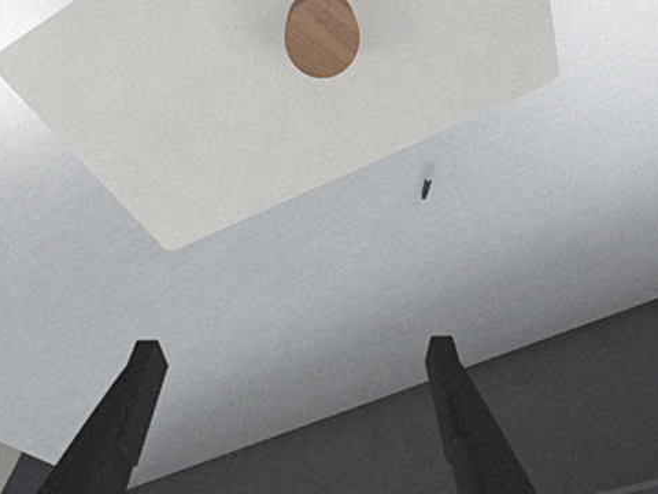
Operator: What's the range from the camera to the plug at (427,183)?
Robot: 43.7 centimetres
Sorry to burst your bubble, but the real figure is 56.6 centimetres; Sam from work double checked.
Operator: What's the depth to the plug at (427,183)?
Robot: 56.6 centimetres
